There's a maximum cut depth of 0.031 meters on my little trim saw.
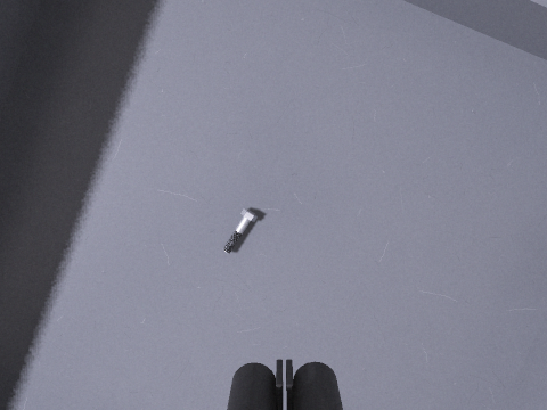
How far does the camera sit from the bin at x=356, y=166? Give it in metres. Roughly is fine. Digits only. 0.29
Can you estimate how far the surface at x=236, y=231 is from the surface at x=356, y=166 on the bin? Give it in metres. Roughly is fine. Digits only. 0.06
